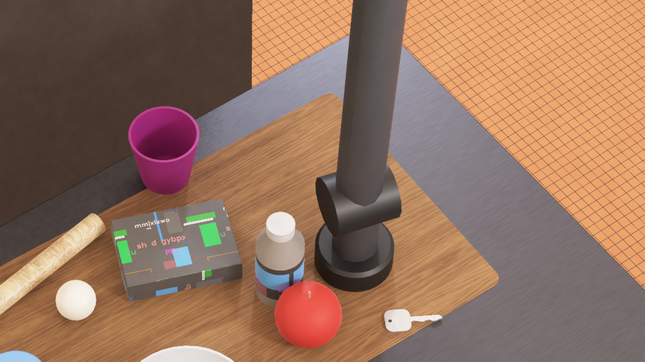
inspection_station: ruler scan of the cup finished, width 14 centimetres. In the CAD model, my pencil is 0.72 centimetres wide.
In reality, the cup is 14 centimetres wide.
